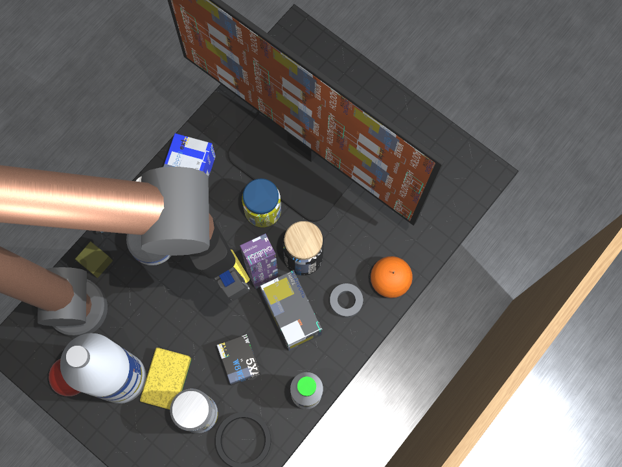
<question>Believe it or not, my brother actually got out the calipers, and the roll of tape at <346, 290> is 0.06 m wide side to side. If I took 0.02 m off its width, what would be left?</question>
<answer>It works out to 0.04 m.</answer>
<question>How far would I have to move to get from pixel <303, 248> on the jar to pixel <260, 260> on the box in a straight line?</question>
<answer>0.1 m</answer>
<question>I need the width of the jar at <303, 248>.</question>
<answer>0.07 m wide.</answer>
